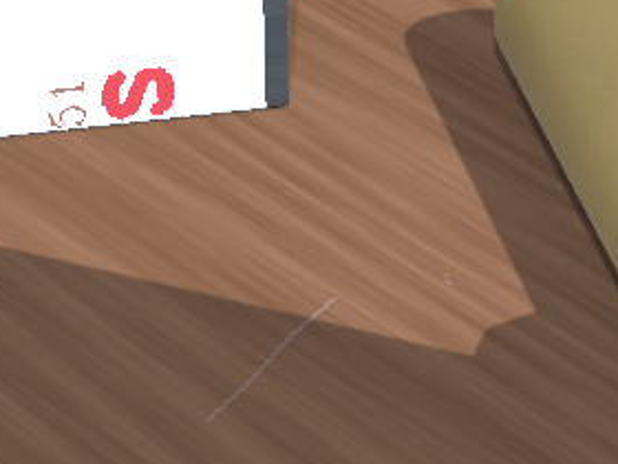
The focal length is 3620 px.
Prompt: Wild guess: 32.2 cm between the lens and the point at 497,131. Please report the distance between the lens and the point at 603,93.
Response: 35.6 cm

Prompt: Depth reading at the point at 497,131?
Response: 38.2 cm

